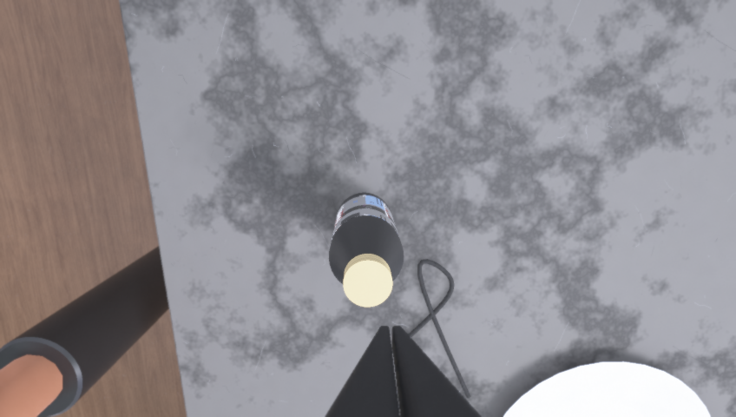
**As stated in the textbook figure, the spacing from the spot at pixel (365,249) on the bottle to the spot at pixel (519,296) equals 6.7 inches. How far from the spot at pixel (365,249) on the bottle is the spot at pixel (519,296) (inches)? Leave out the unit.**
6.7

